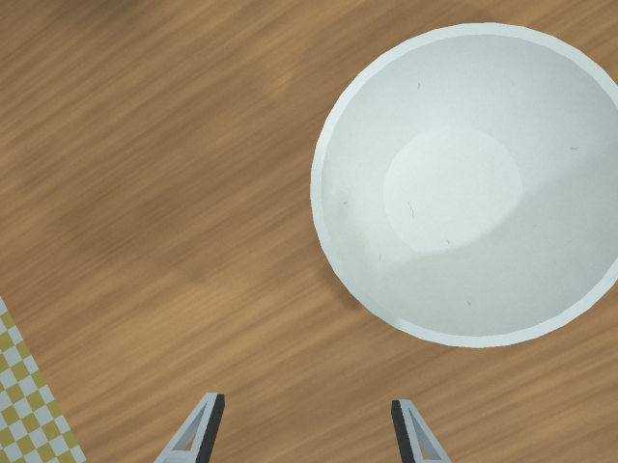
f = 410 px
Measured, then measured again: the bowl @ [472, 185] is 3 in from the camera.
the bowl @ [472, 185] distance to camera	3 in
